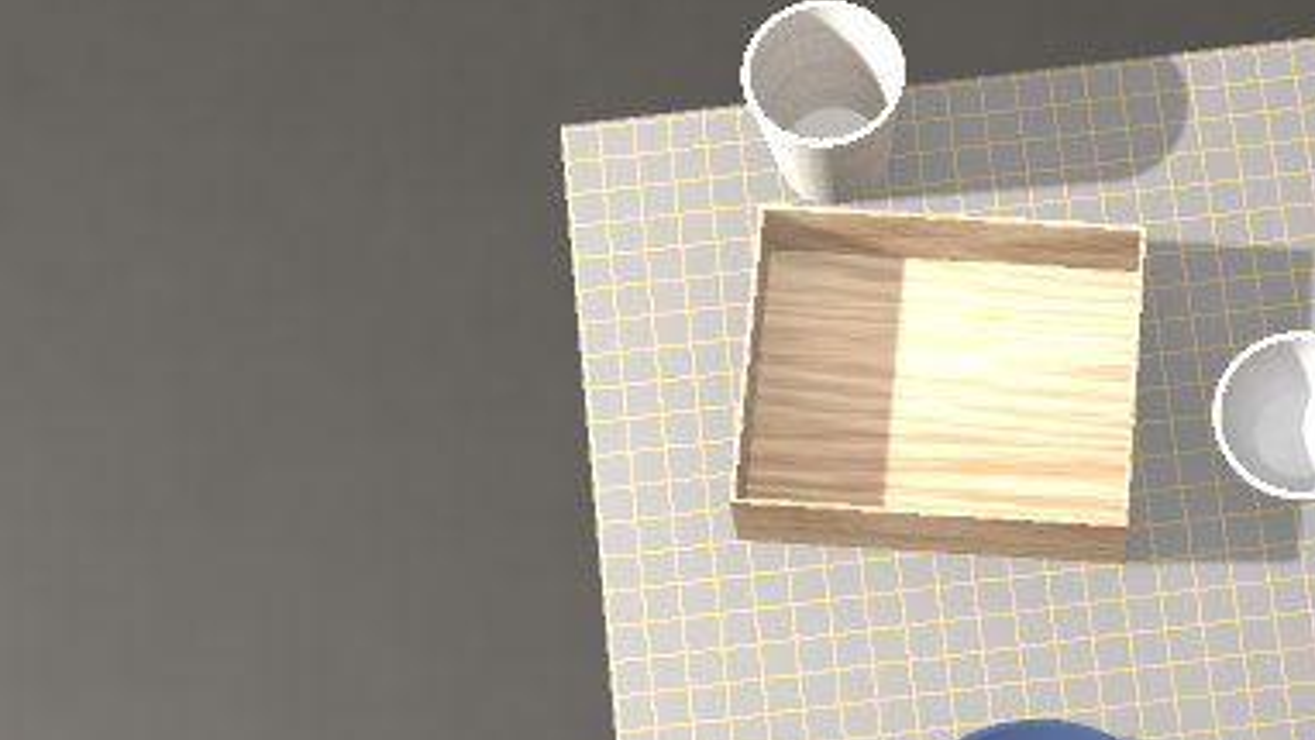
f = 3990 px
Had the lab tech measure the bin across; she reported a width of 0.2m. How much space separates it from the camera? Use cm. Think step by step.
Real size ≈ 20.0 cm (your figure)
Edges: (745, 371), (1133, 395)
Size in pixels = √((1133 − 745)² + (395 − 371)²) = 389 px
Depth = focal length × real size ÷ size in pixels = 3990 × 20.0 ÷ 389 = 205.1 cm
